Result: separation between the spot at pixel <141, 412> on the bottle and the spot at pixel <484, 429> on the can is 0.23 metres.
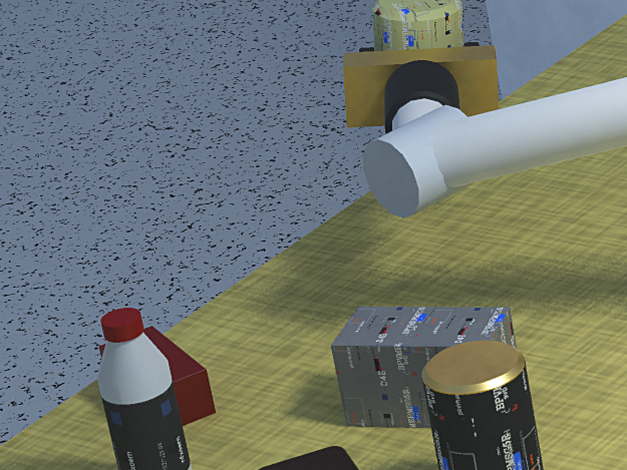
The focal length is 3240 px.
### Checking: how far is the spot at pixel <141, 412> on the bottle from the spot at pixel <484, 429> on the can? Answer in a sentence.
I get 0.23 metres.

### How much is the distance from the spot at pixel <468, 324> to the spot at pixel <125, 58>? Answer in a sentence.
I get 2.6 metres.

